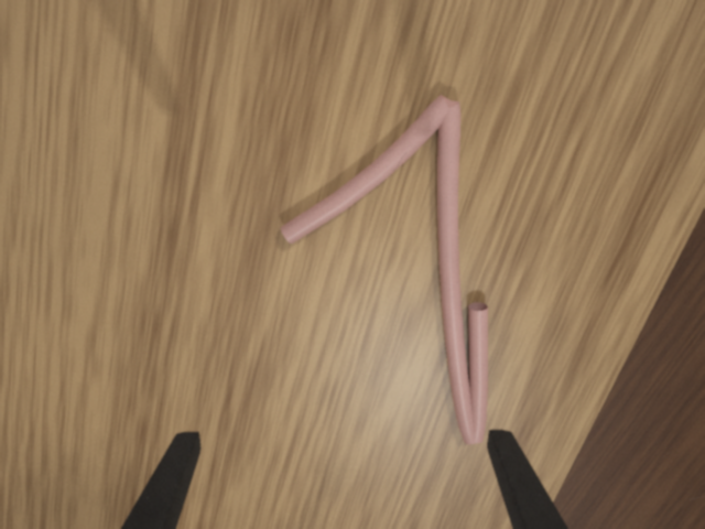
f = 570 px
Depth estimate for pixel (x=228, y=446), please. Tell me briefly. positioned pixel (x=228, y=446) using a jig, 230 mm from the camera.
Based on your figure, 230 mm.
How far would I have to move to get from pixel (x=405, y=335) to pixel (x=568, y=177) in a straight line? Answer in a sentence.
I get 79 mm.
